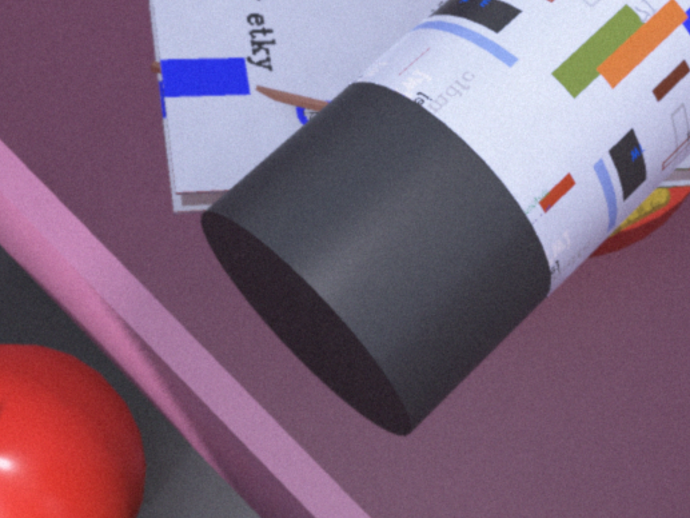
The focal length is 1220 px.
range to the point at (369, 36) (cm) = 31.3
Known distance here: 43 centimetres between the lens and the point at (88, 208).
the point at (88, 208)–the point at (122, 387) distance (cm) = 6.5
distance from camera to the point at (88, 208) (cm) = 43
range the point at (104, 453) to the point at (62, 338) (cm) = 8.2
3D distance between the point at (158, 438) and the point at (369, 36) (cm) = 16.6
